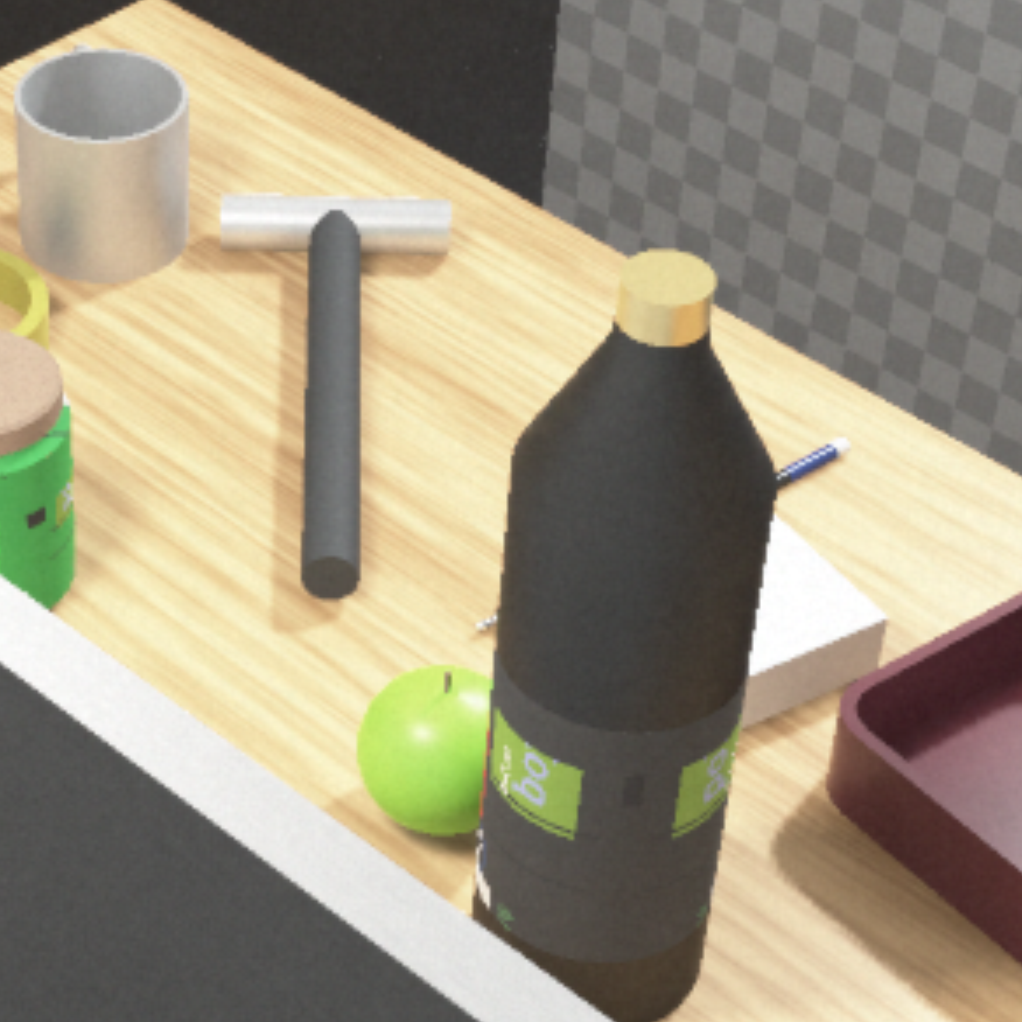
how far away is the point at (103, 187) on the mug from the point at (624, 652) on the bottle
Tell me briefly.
Close to 0.523 metres.
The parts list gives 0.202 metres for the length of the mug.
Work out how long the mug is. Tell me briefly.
0.202 metres.
